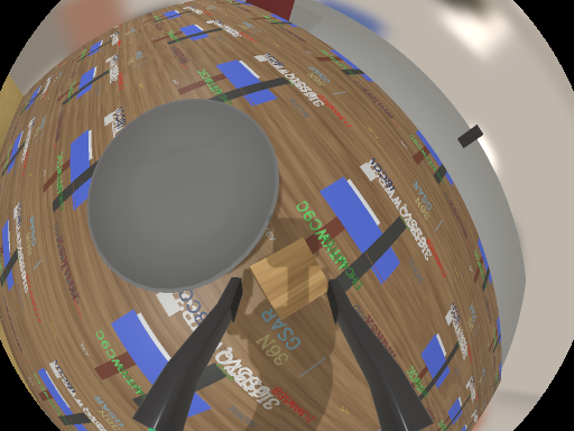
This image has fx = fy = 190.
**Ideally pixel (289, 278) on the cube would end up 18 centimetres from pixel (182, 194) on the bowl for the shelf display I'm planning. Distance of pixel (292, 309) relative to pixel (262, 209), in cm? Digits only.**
8

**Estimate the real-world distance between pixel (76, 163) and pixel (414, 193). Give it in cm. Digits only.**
48

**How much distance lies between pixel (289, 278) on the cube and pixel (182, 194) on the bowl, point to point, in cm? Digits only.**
13

